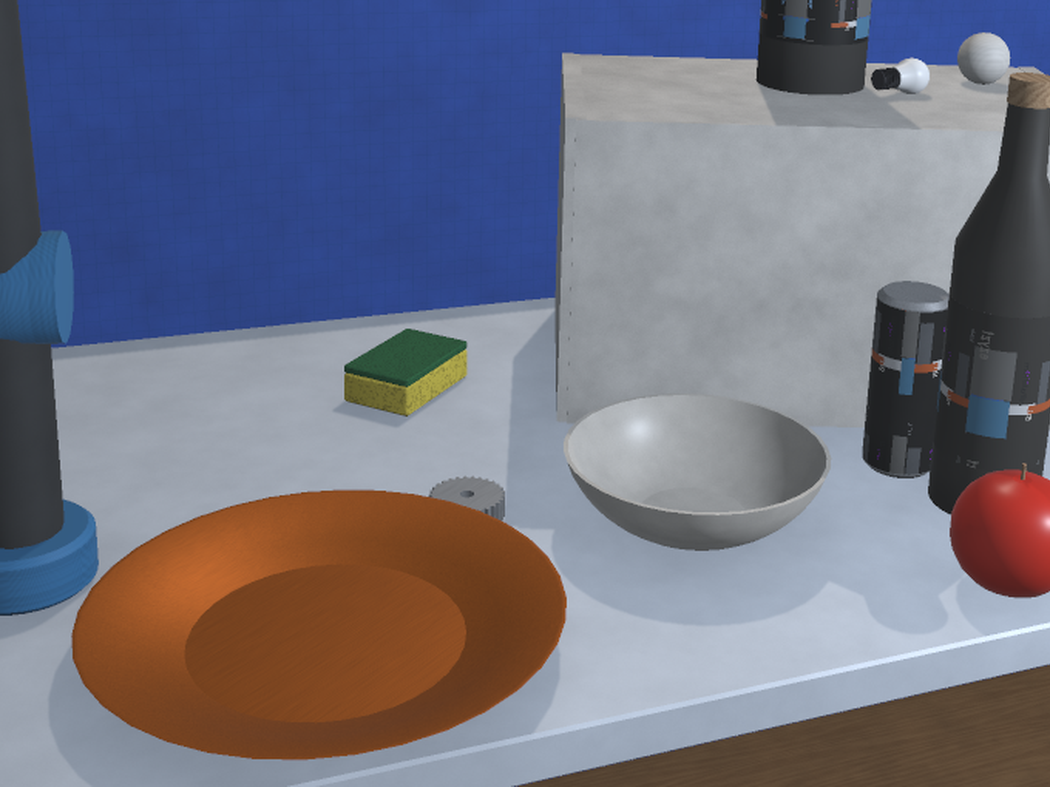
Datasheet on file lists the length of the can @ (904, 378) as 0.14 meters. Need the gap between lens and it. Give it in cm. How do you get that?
Actual span = 14.0 cm (given)
Edge pixels: (893, 475), (914, 281)
Apparent span = √((914 - 893)² + (475 - 281)²) = 195 px
Focal length ≈ 1490 px
Distance = focal length × actual span / apparent span = 1490 × 14.0 / 195 = 107.0 cm
